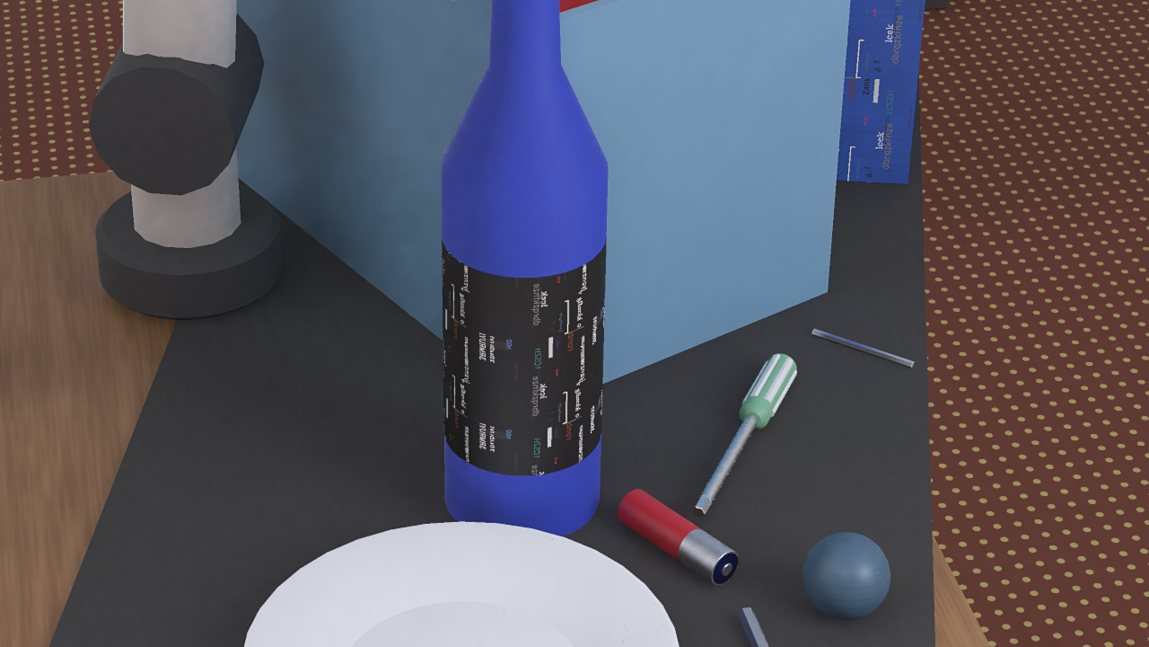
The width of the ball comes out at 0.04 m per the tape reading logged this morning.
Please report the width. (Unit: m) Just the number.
0.04
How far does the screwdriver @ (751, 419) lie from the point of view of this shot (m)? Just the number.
1.39
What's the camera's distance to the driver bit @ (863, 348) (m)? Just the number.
1.46
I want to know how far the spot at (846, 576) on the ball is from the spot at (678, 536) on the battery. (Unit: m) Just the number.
0.09
